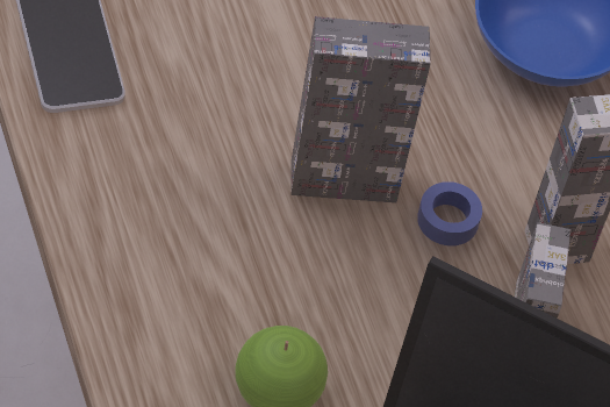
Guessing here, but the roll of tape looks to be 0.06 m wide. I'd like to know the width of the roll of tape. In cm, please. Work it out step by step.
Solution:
Distance ≈ 162.2 cm
Edges: (419, 206), (479, 221)
Span in pixels = √((479 - 419)² + (221 - 206)²) = 62 px
Focal length ≈ 1970 px
Actual span = distance × span in pixels / focal length = 162.2 × 62 / 1970 = 5.1 cm
